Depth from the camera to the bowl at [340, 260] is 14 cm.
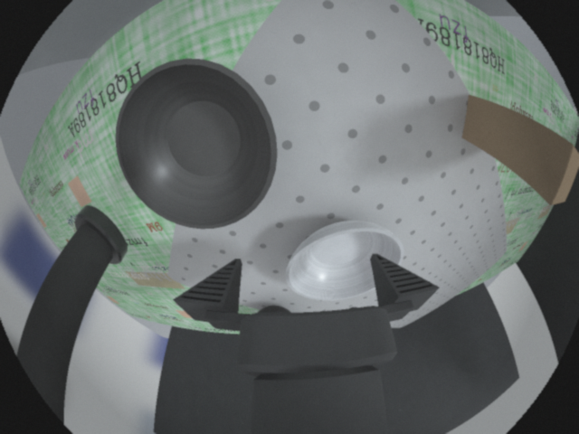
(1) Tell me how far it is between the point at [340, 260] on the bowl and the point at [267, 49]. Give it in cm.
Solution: 14.1 cm
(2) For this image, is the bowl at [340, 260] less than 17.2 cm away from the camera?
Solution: Yes.
